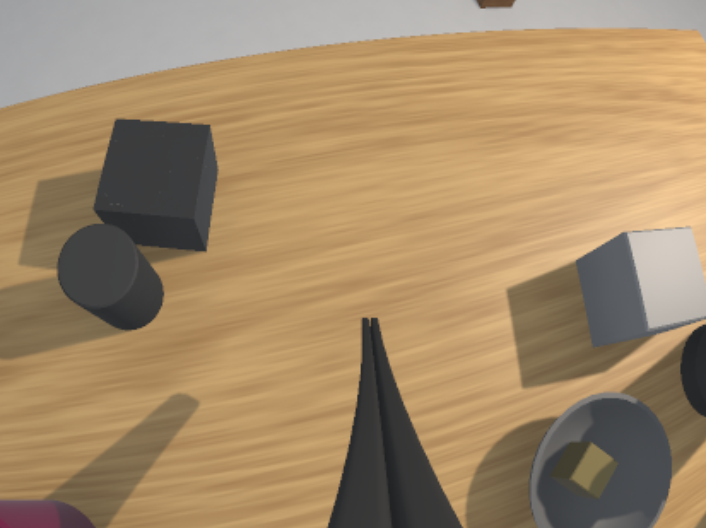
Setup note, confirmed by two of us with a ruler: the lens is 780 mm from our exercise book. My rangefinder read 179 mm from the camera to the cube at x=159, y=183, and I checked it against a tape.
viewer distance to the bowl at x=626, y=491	204 mm
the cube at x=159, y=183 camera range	179 mm
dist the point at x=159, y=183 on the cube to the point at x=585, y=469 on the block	198 mm
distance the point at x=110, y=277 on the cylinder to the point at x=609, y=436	215 mm
